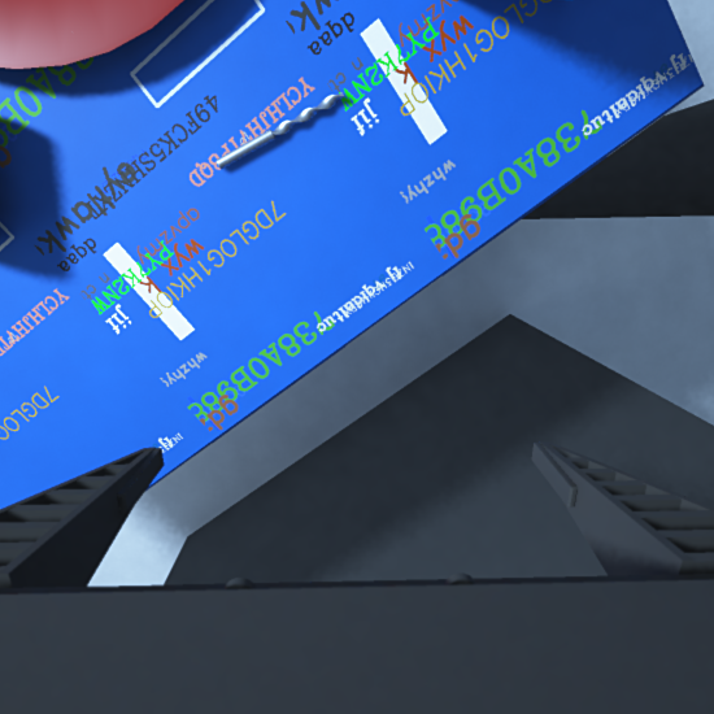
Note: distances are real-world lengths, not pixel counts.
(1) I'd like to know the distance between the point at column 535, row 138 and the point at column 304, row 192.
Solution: Around 0.115 meters.
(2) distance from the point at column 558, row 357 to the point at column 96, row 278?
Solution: Around 0.693 meters.
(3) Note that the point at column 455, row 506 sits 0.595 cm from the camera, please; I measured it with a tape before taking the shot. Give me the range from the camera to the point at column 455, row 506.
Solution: About 0.595 meters, going by the photo. Is 0.595 cm a typo?
